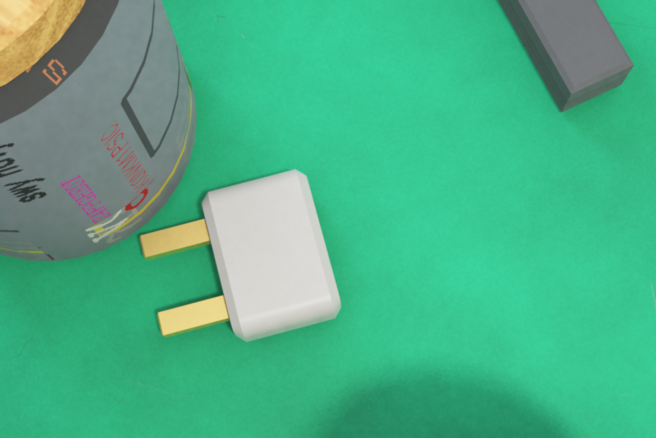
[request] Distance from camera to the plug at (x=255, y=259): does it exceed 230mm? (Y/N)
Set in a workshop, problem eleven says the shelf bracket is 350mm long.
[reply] Y
